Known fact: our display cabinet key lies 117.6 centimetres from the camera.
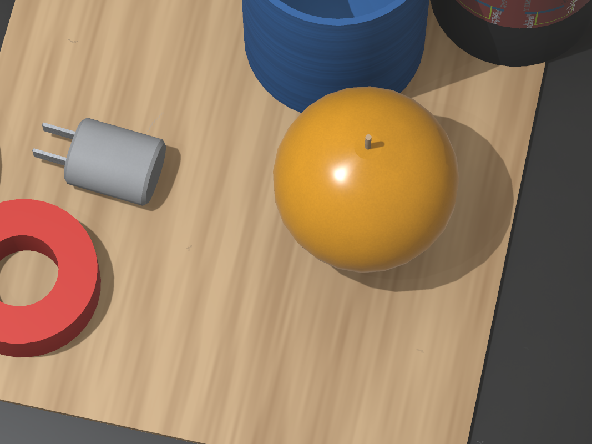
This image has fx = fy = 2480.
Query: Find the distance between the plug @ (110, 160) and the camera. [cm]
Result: 106.1 centimetres.
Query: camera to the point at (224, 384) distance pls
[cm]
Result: 105.1 centimetres.
